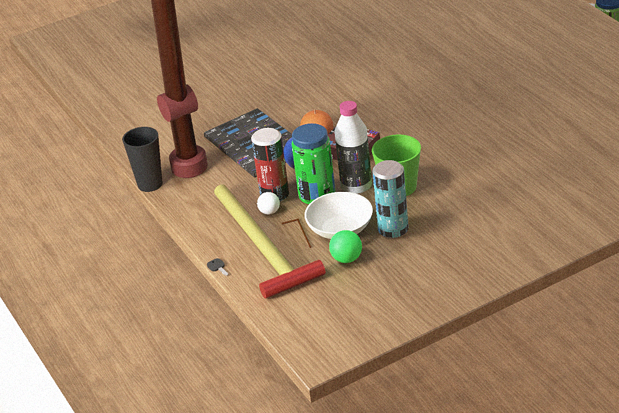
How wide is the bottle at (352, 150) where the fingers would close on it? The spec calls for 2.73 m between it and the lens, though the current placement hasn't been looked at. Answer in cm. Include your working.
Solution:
Distance from the camera ≈ 256.4 cm
Edges: (336, 148), (368, 145)
Apparent size = √((368 - 336)² + (148 - 145)²) = 32 px
Focal length ≈ 1450 px
Actual size = distance from the camera · apparent size / focal length = 256.4 · 32 / 1450 = 5.7 cm
